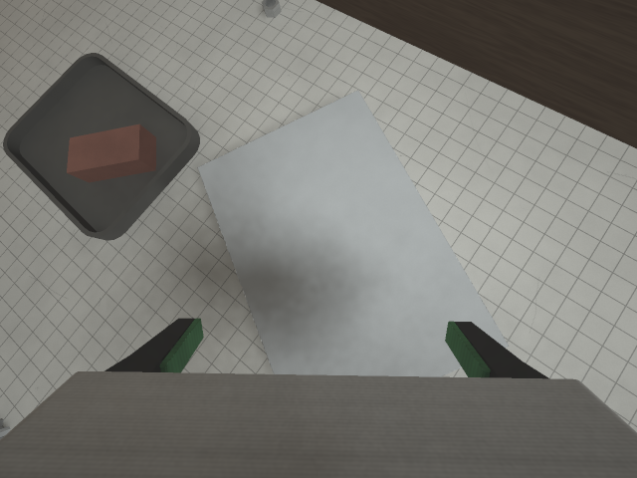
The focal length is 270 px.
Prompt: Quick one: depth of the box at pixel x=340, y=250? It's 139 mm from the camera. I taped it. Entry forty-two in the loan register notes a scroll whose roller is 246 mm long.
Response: 139 mm

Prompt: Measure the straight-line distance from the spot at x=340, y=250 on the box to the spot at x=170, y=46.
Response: 204 mm

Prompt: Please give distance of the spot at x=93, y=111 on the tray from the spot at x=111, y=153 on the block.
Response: 60 mm

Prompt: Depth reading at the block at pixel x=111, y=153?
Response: 170 mm

